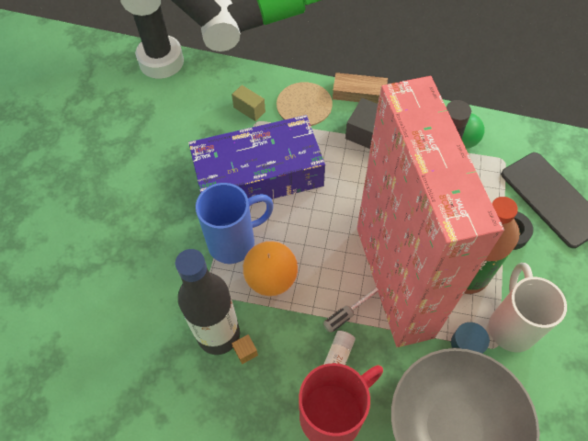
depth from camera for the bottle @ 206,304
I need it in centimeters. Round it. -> 65cm.
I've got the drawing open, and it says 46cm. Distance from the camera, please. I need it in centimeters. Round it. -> 46cm.
